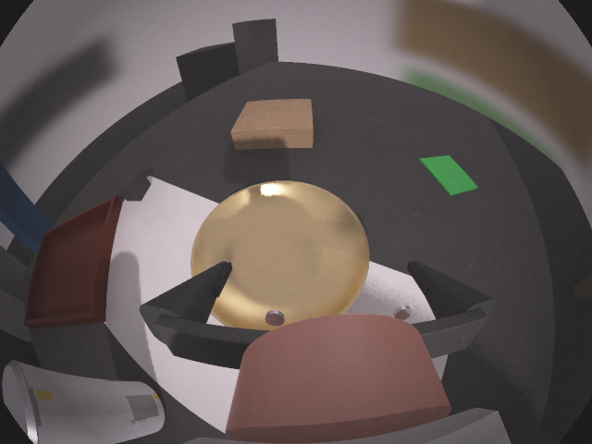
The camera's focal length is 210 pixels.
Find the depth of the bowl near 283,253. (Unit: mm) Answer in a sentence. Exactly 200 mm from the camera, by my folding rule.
The stated value is 200 mm.
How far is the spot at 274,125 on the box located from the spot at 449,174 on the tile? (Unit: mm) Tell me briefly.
Straight line: 279 mm.
